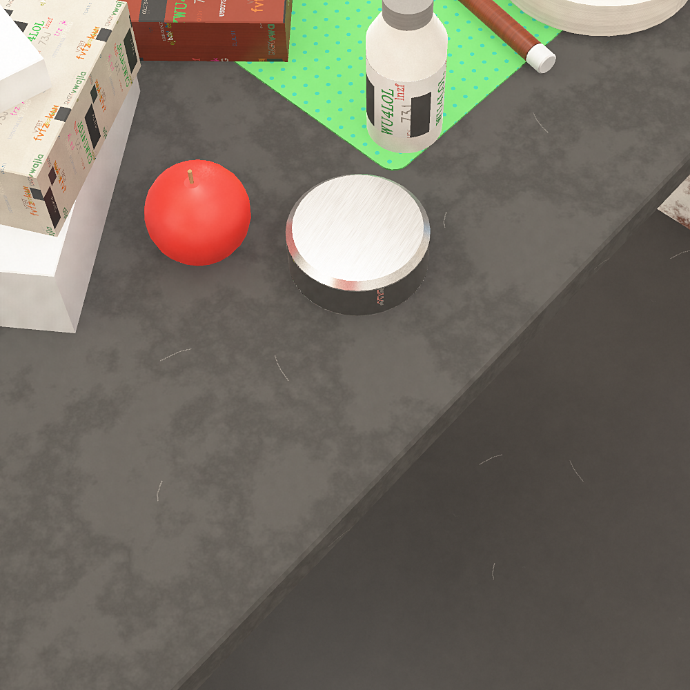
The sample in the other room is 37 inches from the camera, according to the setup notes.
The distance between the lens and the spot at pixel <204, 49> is 34 inches.
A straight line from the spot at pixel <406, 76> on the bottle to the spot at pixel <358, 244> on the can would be 4 inches long.
